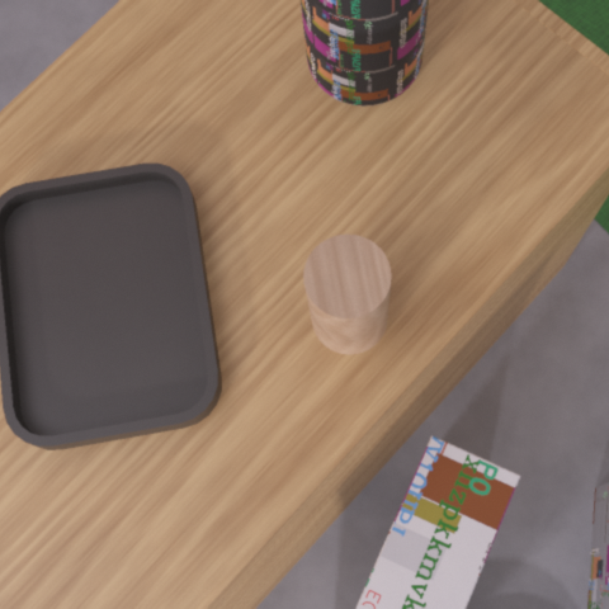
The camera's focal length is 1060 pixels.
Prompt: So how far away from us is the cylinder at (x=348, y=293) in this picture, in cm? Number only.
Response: 48.6

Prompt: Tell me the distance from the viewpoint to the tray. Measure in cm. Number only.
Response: 56.4

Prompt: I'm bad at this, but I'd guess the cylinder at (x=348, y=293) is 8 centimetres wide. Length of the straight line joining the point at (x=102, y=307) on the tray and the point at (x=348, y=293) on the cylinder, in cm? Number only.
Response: 15.3

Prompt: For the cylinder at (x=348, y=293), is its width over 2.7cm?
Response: yes

